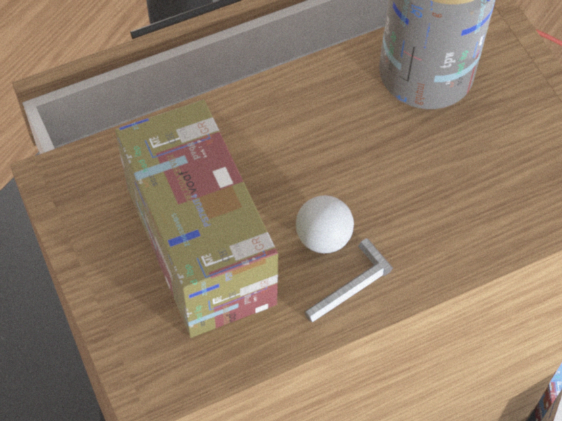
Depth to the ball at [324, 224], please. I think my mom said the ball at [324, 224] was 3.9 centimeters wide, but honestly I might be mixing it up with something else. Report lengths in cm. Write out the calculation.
Actual span ≈ 3.9 cm
Edge pixels: (296, 224), (353, 224)
Span in the image = 353 - 296 = 57 px
Focal length ≈ 1150 px
Depth = focal length × actual span / span in the image = 1150 × 3.9 / 57 = 78.7 cm
